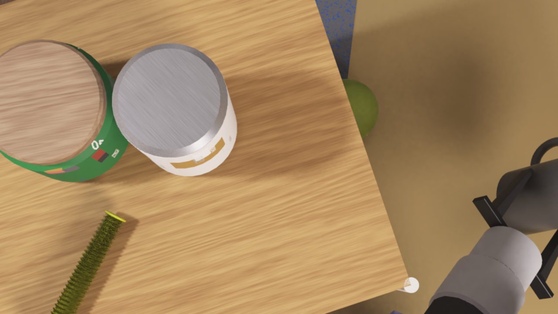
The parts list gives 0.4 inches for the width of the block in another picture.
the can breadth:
2.5 inches
